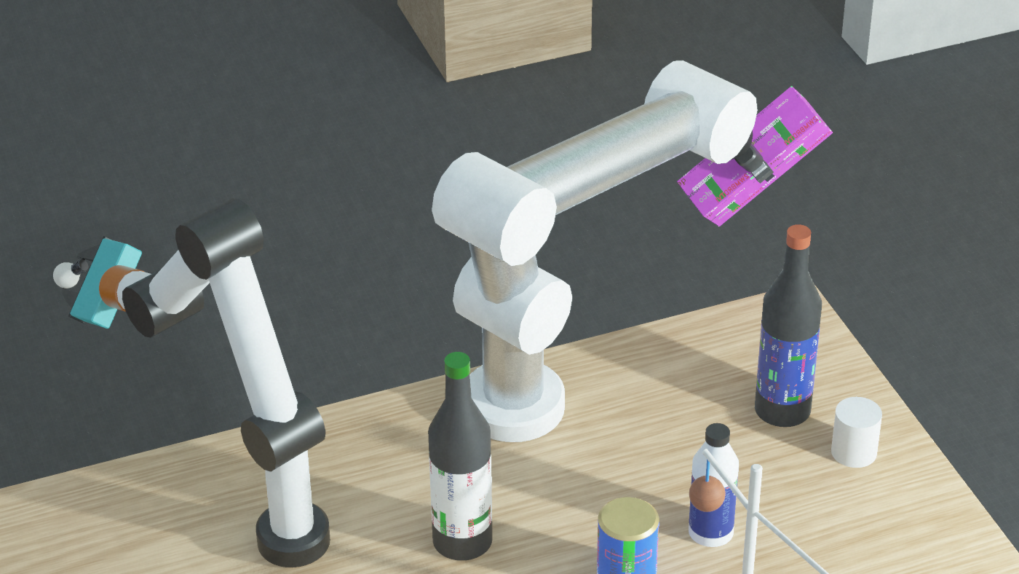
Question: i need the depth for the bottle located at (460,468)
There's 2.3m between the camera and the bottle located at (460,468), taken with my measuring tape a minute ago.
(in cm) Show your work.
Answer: Depth = 230.0 cm (given)
No estimate is needed, so the answer is 230.0 cm.
